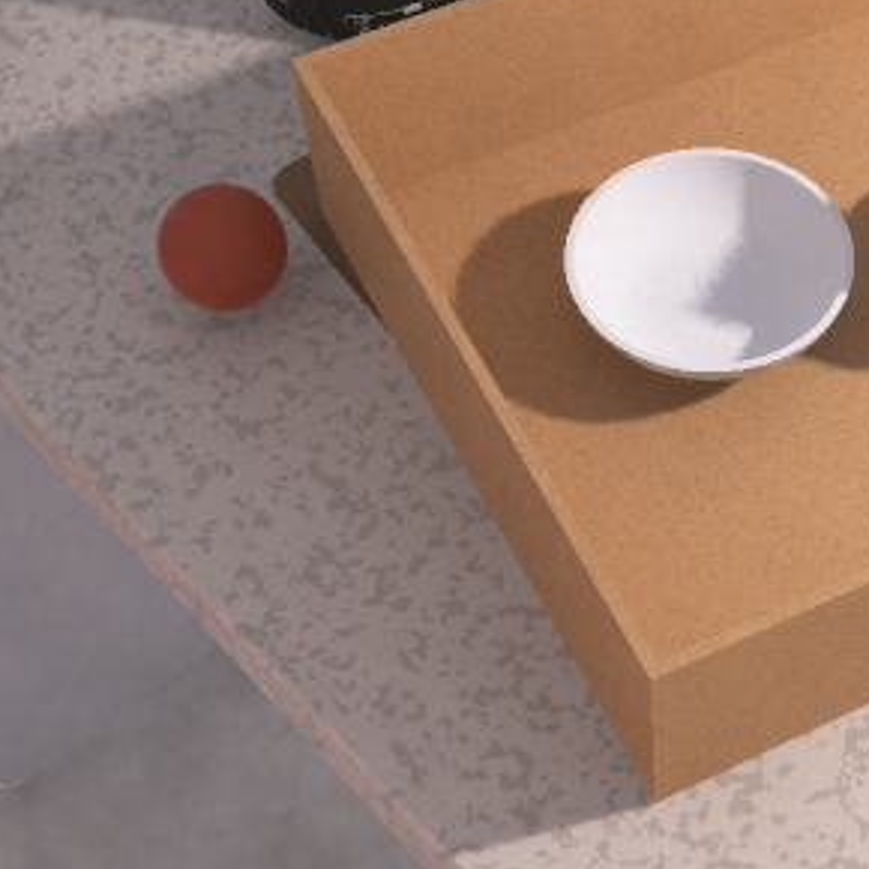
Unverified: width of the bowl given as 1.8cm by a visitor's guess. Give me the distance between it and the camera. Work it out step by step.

True size: about 8.9 cm
Opposite edges: (620, 172), (798, 350)
Size in pixels = sqrt((798 - 620)^2 + (350 - 172)^2) = 252 px
Focal length: about 2270 px
Distance = focal length * true size / size in pixels = 2270 * 8.9 / 252 = 80.2 cm
